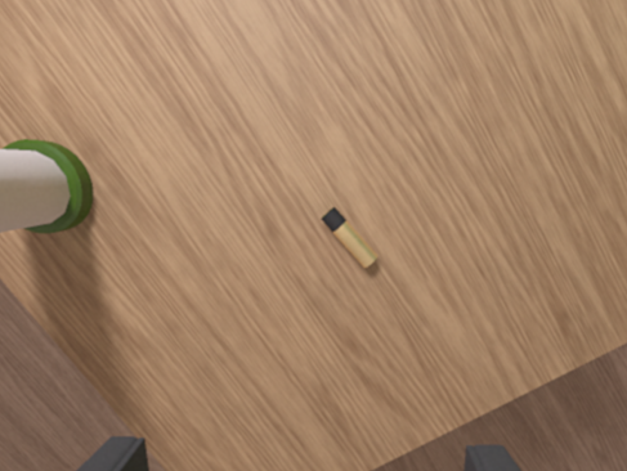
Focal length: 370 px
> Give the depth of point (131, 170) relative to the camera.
38.4 cm
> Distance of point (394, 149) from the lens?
35.7 cm
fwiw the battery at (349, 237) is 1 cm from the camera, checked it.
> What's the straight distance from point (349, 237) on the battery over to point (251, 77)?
17.3 cm
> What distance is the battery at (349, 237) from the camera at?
About 35.7 cm, going by the photo. Is 1 cm a typo?
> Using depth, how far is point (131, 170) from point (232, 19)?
17 cm
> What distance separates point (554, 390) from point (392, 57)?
133.6 cm
